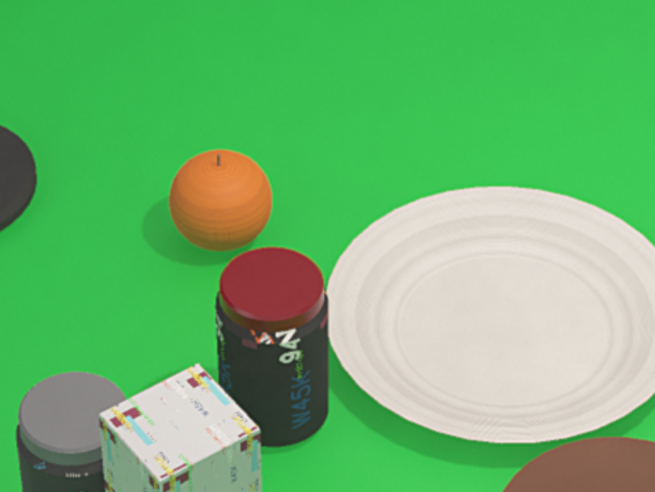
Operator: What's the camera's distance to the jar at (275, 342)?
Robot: 1.76 m
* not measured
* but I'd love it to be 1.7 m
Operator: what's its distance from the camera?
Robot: 1.76 m
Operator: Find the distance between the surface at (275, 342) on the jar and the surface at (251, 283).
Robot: 0.04 m
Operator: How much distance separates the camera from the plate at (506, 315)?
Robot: 1.92 m
